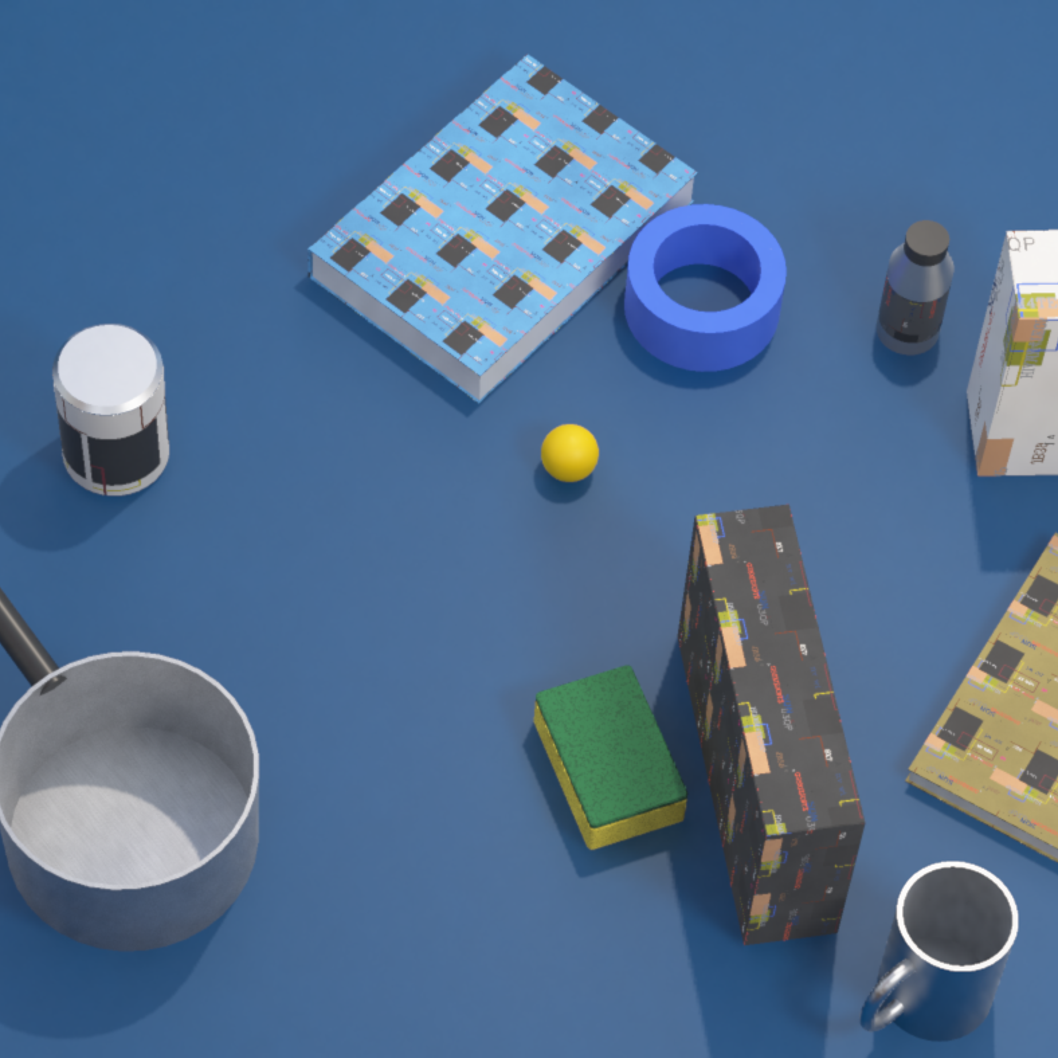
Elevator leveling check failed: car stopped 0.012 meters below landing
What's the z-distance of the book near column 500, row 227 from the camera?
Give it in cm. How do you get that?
Actual size ≈ 16.9 cm
Opposite edges: (427, 144), (581, 307)
Apparent size = sqrt((581 - 427)^2 + (307 - 144)^2) = 224 px
Focal length ≈ 3740 px
Depth = focal length * actual size / apparent size = 3740 * 16.9 / 224 = 282.2 cm
